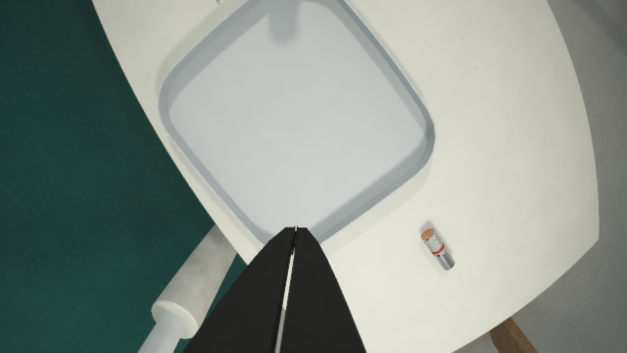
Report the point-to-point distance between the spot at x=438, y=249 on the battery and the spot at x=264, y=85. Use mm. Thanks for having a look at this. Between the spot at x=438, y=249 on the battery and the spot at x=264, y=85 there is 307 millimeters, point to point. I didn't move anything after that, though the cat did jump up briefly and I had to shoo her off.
307

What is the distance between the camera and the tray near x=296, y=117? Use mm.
318

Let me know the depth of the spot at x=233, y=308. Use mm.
79

